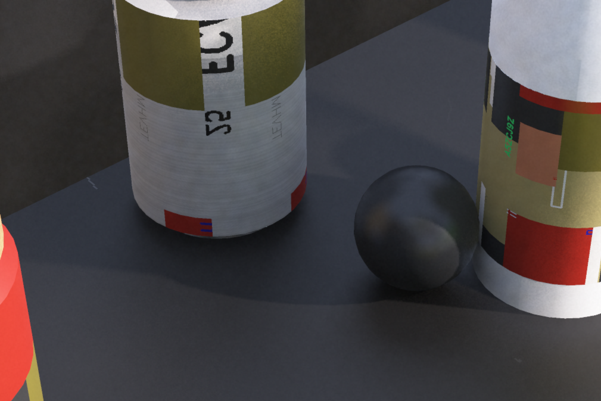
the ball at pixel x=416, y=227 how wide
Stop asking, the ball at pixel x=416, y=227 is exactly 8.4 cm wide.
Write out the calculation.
Physical span: about 8.4 cm (your figure)
So the width is 8.4 cm.
